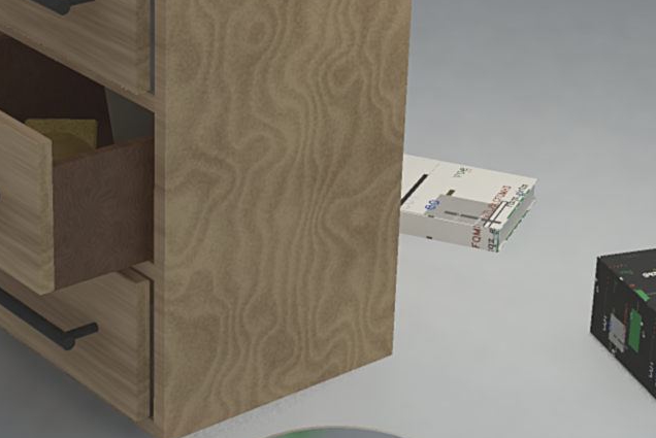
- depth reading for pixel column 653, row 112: 215 centimetres
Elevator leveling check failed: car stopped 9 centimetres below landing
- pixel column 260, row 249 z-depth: 152 centimetres
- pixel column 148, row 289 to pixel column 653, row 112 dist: 83 centimetres
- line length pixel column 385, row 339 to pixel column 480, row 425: 12 centimetres
